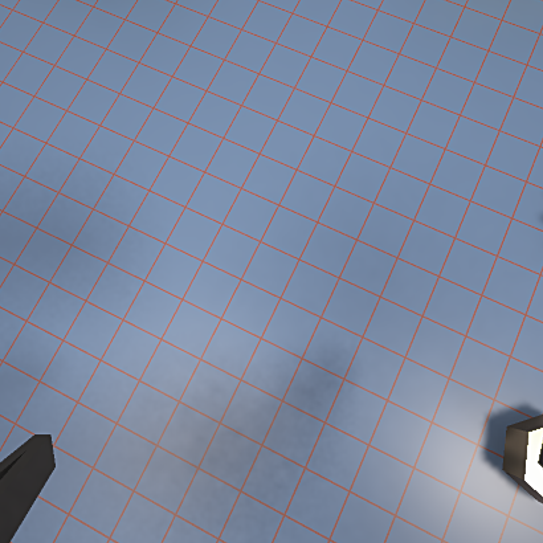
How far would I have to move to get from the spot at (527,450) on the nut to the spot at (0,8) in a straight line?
Estimated: 28.2 centimeters.

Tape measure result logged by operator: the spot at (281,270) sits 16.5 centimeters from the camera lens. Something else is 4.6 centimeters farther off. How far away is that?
It works out to 21.1 centimeters.

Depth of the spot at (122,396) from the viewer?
Depth: 15.5 centimeters.

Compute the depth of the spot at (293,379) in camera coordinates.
The camera is 15.5 centimeters from the spot at (293,379).

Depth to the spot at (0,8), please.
It's 19.6 centimeters away.

